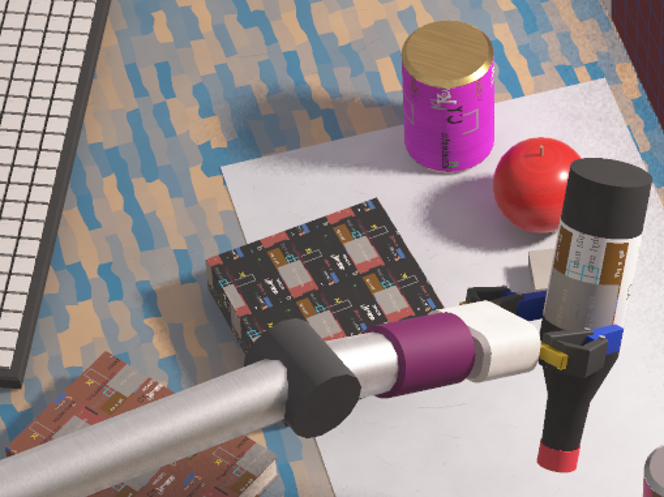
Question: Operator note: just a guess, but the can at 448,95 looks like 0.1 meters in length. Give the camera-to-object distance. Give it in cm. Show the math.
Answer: True size ≈ 12.4 cm
Endpoints: (448, 21), (448, 171)
Size in pixels = 171 - 21 = 150 px
Focal length ≈ 3680 px
Depth = focal length · true size / size in pixels = 3680 · 12.4 / 150 = 304.2 cm
